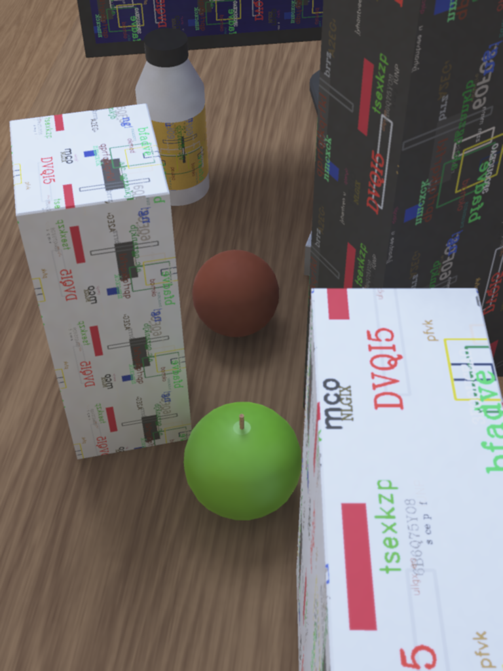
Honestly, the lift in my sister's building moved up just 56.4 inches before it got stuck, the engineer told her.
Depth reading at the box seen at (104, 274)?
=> About 17.6 inches
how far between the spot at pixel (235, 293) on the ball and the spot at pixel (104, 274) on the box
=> About 5.5 inches
